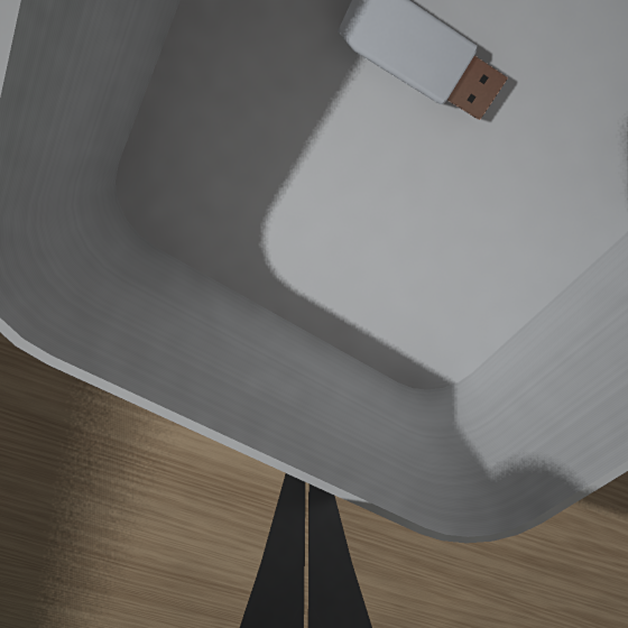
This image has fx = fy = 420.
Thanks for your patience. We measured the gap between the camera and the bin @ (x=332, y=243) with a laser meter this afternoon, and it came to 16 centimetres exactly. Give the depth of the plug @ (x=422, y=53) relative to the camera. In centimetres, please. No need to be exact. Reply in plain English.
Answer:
In camera coordinates, the plug @ (x=422, y=53) has a depth of 12 centimetres.
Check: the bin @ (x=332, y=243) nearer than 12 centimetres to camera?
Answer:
No
